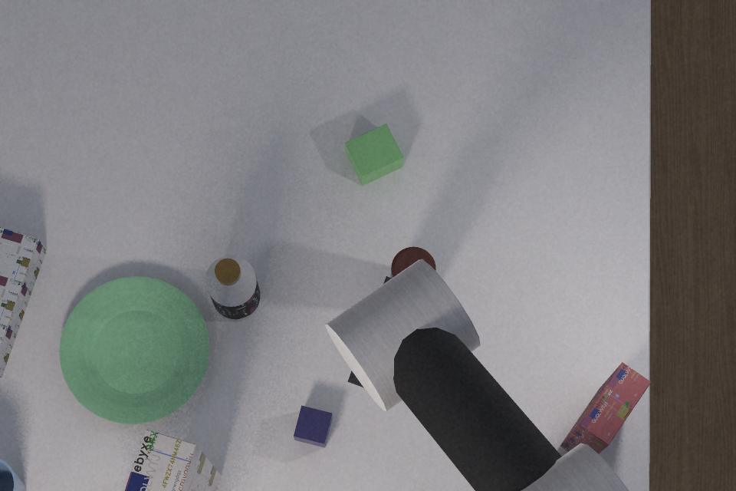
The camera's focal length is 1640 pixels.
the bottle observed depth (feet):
6.3
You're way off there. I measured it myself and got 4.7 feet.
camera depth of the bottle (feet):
4.7
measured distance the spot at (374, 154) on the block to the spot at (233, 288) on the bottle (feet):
0.7
